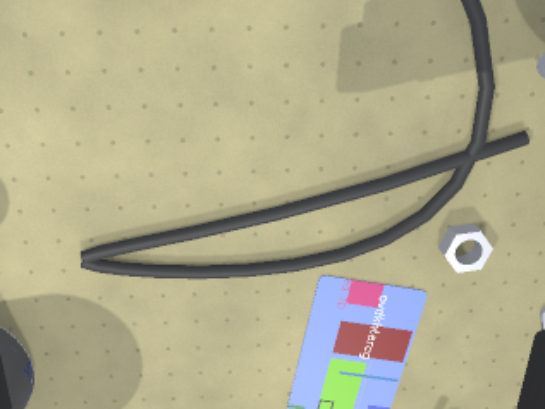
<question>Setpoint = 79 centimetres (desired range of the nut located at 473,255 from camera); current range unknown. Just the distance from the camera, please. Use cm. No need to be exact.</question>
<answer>28 centimetres</answer>
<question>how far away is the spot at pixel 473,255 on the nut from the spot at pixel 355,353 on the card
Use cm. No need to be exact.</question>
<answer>8 centimetres</answer>
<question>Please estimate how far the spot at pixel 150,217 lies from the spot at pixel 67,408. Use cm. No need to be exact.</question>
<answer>12 centimetres</answer>
